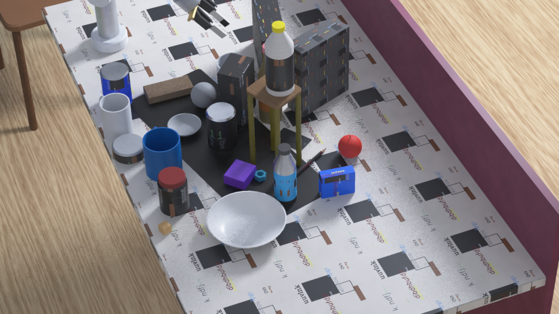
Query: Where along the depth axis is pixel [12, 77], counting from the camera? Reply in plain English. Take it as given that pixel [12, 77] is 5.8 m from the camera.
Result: No need to estimate: it's 5.8 m.
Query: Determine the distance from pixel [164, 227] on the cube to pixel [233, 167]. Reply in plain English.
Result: I get 0.28 m.
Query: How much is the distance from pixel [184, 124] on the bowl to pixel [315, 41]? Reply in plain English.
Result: I get 0.45 m.
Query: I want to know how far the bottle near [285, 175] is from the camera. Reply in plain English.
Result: Depth: 3.76 m.
